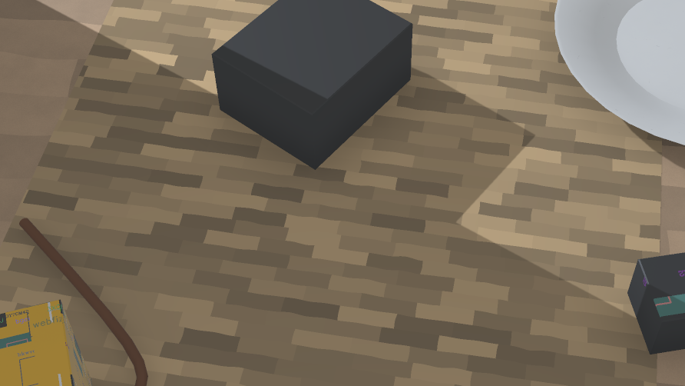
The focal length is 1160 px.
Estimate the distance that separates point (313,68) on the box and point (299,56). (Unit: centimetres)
1.5

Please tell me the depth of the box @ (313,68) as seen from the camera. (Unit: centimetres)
78.5

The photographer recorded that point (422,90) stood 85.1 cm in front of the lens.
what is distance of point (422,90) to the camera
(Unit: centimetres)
85.1

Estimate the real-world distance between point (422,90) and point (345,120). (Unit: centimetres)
7.8

